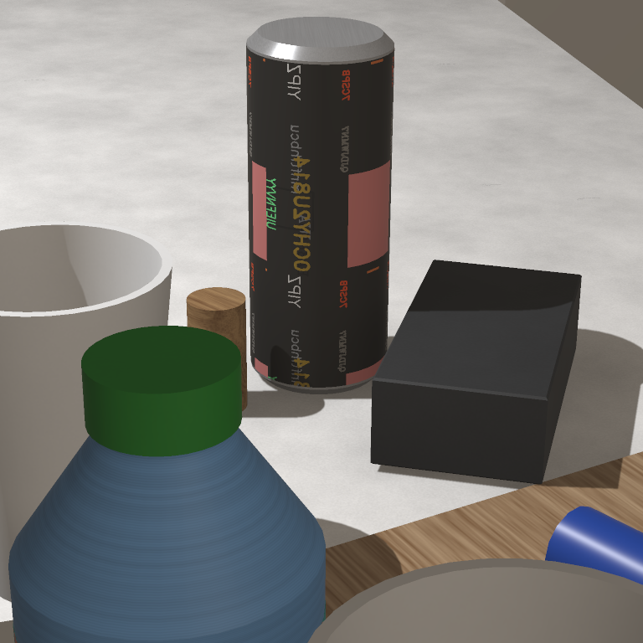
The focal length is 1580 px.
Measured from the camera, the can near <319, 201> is 56.4 centimetres away.
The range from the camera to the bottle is 29.4 centimetres.
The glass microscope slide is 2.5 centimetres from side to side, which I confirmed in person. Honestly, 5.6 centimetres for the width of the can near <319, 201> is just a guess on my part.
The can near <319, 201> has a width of 5.2 centimetres.
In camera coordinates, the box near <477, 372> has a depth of 53.9 centimetres.
